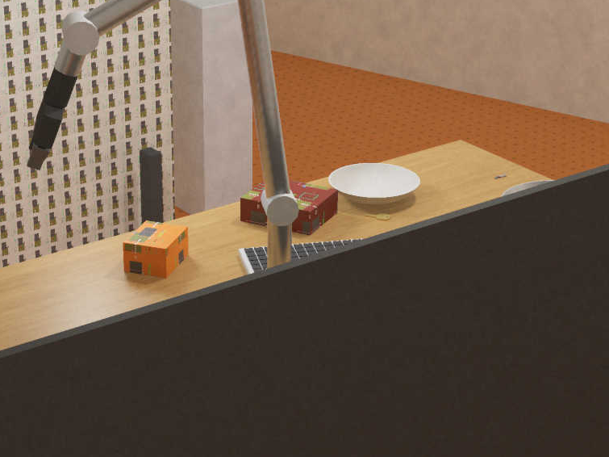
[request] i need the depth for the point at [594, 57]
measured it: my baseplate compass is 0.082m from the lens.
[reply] roughly 6.62m
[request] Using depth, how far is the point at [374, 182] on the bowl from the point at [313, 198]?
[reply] roughly 0.23m
